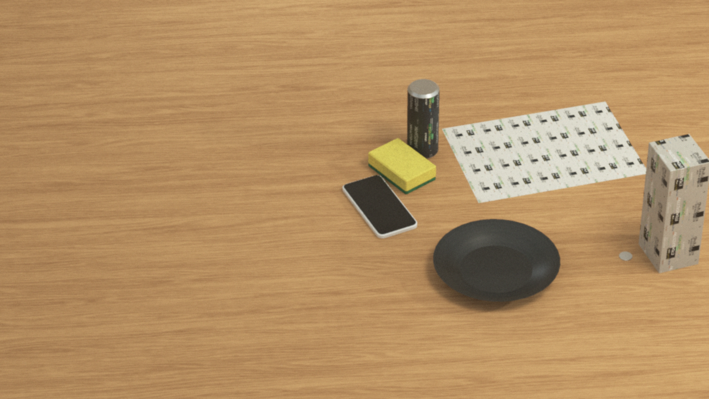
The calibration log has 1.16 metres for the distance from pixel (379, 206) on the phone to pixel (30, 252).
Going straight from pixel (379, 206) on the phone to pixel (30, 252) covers 1.16 metres.
